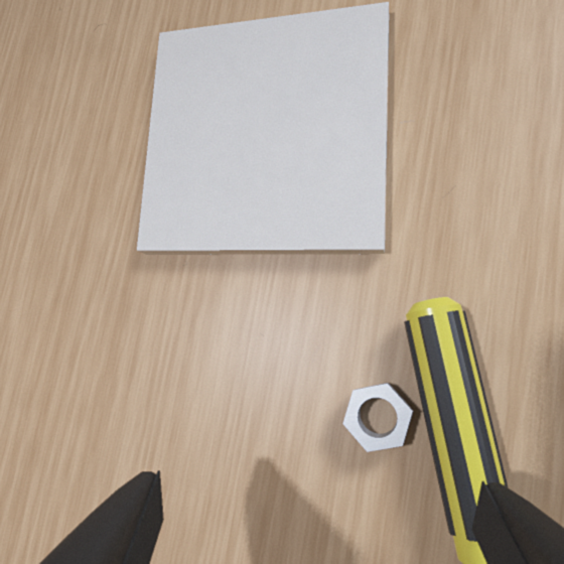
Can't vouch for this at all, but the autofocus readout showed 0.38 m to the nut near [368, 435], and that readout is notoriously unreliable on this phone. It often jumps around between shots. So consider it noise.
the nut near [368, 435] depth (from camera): 0.15 m
